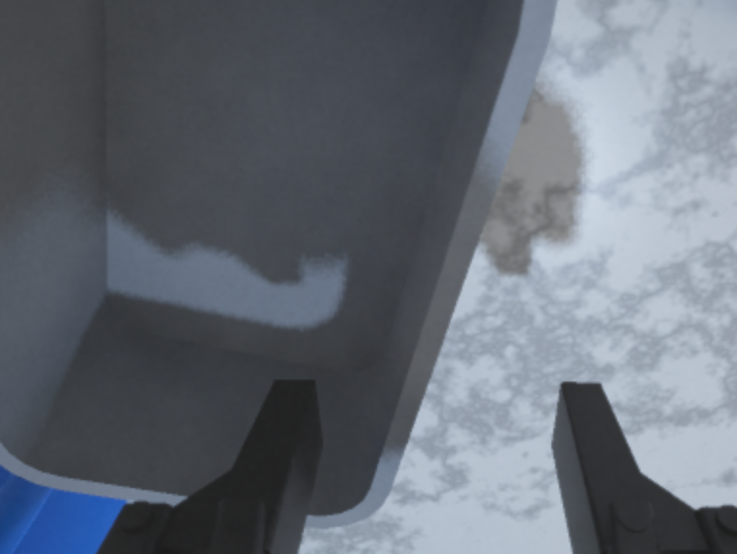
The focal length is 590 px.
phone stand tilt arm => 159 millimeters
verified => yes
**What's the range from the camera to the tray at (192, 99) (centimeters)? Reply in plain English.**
The range from the camera to the tray at (192, 99) is 13.3cm.

